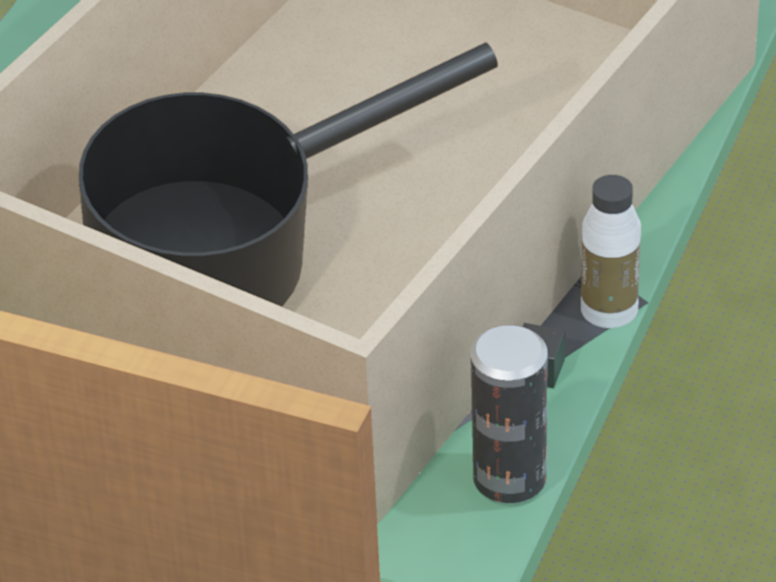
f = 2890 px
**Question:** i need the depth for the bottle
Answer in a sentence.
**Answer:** I'd say 2.14 metres.

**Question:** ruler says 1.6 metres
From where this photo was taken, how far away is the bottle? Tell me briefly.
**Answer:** Using the given value, 1.6 metres.

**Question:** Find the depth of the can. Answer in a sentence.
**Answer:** The depth is 1.49 metres.

